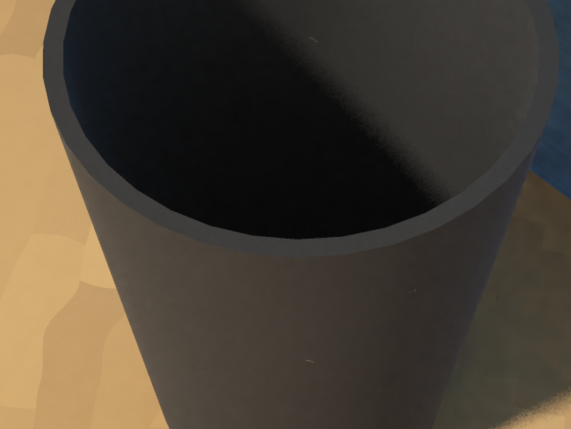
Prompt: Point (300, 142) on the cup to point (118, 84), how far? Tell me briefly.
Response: Measured point to point, point (300, 142) on the cup and point (118, 84) are 48 millimeters apart.

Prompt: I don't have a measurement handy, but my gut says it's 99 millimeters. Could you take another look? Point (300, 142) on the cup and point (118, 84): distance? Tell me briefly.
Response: A straight line from point (300, 142) on the cup to point (118, 84) would be 48 millimeters long.

